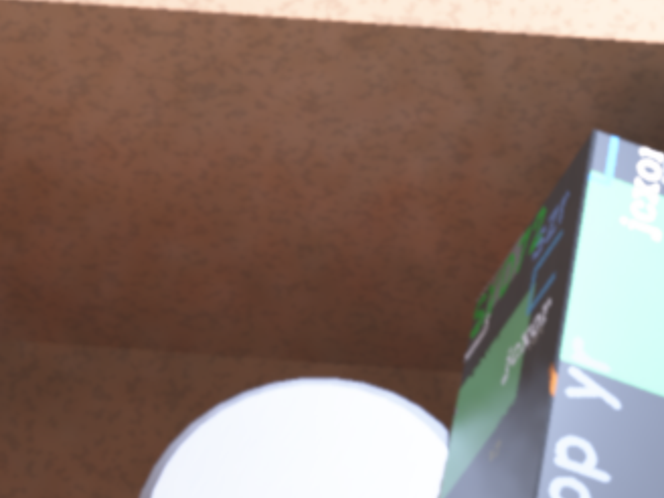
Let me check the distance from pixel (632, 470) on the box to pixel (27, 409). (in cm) 24
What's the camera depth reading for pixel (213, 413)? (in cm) 76
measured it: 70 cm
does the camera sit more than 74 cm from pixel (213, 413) no
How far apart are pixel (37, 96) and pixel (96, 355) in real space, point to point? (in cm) 12
